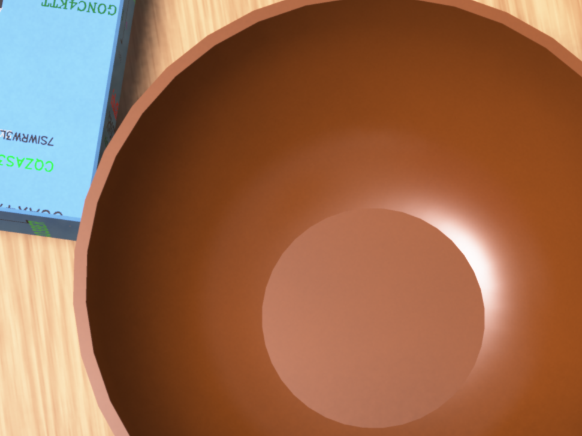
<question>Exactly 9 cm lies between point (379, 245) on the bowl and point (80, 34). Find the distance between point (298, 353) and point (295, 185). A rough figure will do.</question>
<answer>Straight-line distance, point (298, 353) to point (295, 185): 4 cm.</answer>
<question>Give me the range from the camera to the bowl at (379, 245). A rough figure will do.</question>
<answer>Seen from the camera, the bowl at (379, 245) lies at a depth of 62 cm.</answer>
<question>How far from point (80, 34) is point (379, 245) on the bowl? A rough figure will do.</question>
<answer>Measured point to point, point (379, 245) on the bowl and point (80, 34) are 9 cm apart.</answer>
